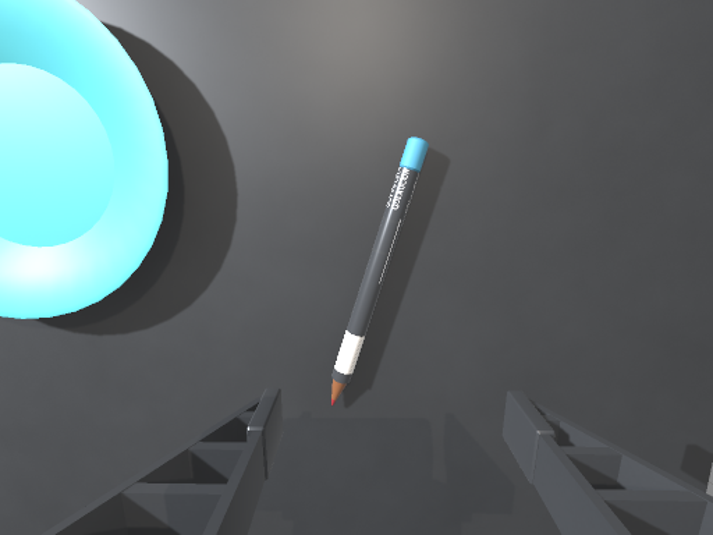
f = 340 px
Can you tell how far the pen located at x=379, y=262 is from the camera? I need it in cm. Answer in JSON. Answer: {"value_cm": 16.9}
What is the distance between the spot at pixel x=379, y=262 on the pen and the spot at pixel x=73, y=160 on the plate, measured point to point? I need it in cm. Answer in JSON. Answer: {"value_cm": 15.9}
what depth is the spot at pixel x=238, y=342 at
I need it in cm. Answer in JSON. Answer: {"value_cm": 18.8}
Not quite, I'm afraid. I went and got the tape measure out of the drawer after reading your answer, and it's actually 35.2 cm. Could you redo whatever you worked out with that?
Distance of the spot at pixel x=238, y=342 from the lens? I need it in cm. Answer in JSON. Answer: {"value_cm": 35.2}
